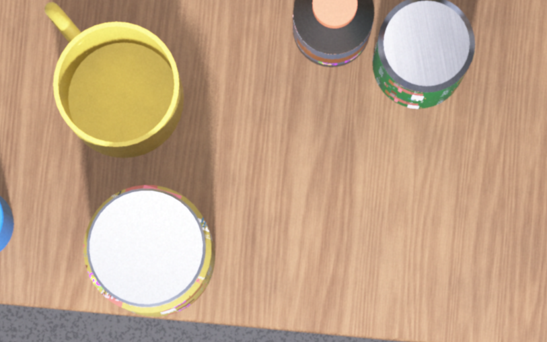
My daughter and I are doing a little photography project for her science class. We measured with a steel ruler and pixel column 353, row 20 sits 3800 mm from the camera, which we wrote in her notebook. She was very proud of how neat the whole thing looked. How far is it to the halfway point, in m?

1.9 metres

